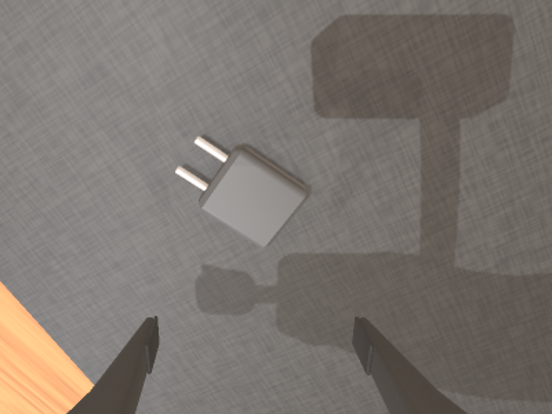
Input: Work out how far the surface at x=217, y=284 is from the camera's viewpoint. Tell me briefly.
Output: The surface at x=217, y=284 is at a depth of 222 mm.
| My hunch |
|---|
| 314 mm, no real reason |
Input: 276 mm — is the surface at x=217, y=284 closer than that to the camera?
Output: yep
